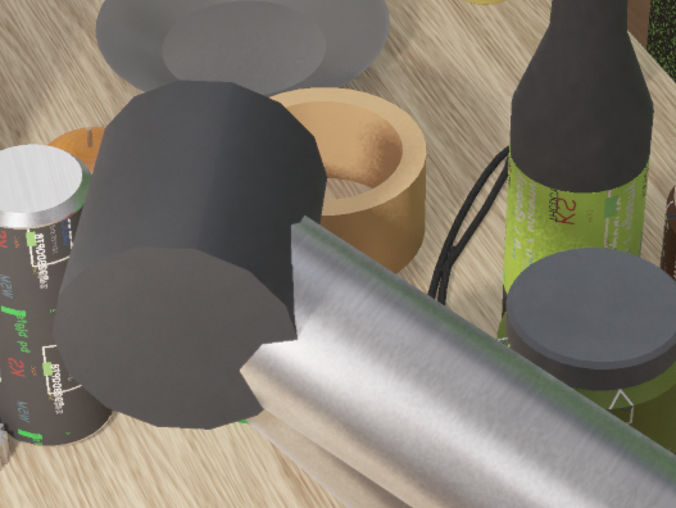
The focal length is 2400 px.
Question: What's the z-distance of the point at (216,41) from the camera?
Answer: 1280 millimeters

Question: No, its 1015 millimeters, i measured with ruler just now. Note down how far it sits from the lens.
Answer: 1015 millimeters

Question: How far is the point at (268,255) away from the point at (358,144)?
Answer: 344 millimeters

